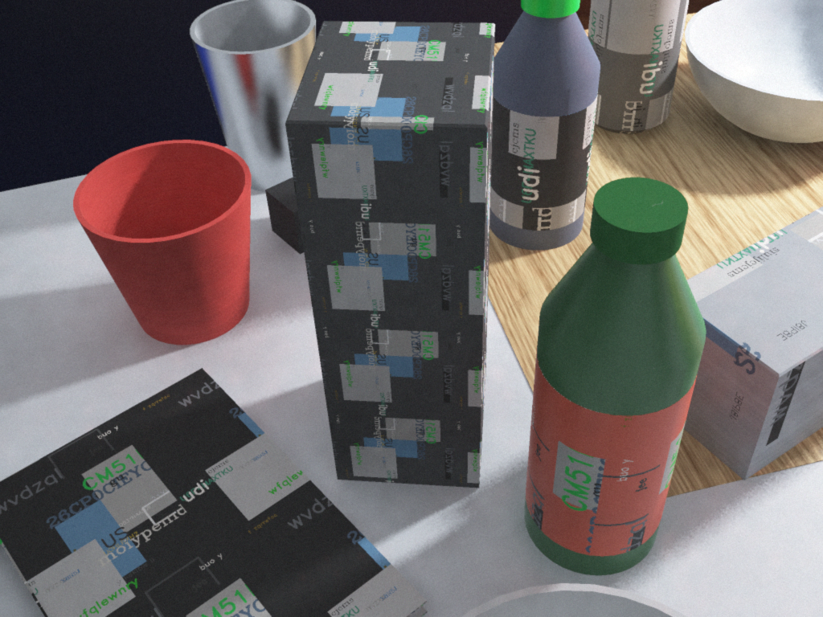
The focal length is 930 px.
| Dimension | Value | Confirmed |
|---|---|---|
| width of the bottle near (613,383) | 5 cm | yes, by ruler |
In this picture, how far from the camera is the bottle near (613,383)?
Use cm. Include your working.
Actual span = 5.0 cm (your figure)
Edges: (536, 356), (691, 394)
Span in the image = sqrt((691 - 536)**2 + (394 - 356)**2) = 160 px
Distance from the camera = focal length * actual span / span in the image = 930 * 5.0 / 160 = 29.1 cm
